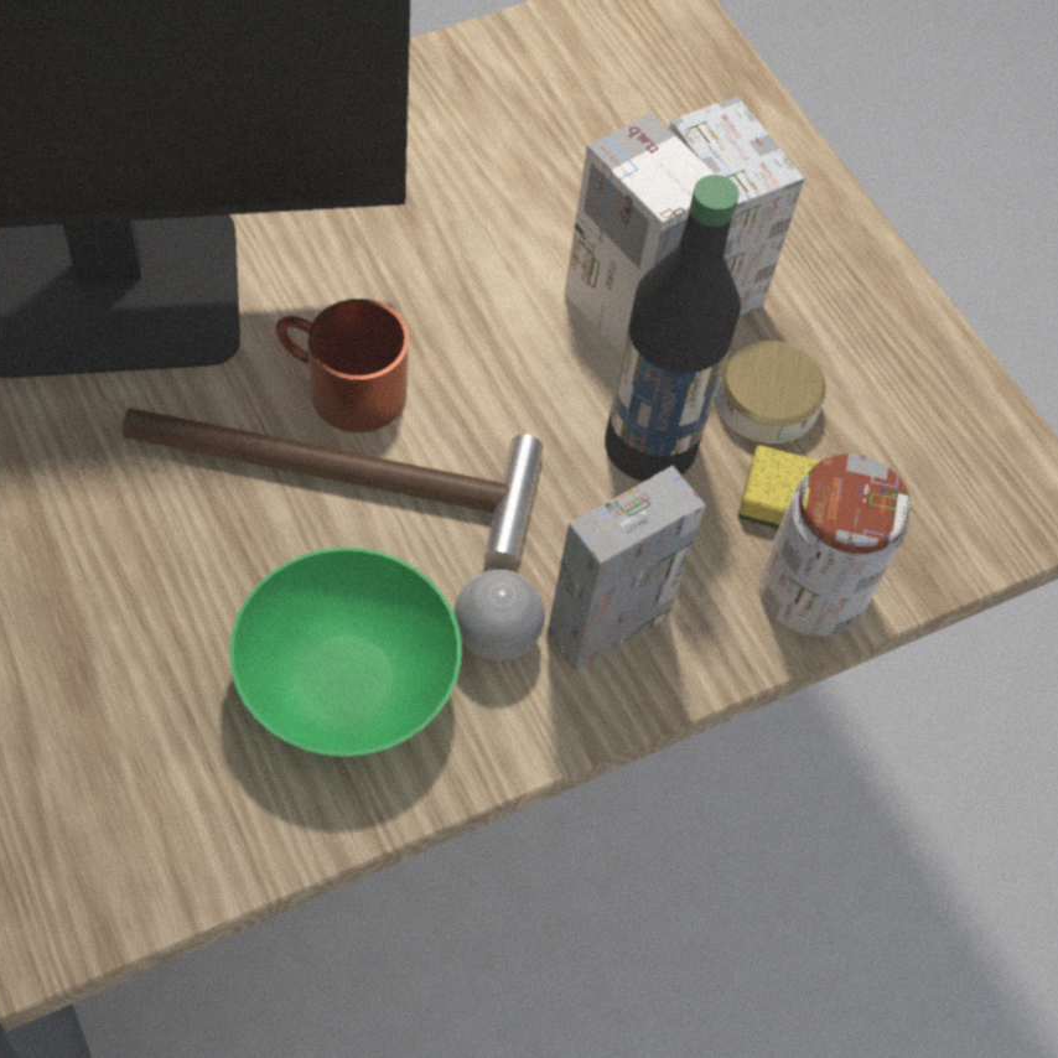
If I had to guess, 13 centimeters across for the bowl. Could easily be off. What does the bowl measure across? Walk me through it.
Depth: about 121.3 cm
Edges: (268, 728), (422, 574)
Span in the image = sqrt((422 - 268)^2 + (728 - 574)^2) = 218 px
Focal length: about 1650 px
Physical span = depth * span in the image / focal length = 121.3 * 218 / 1650 = 16.0 cm
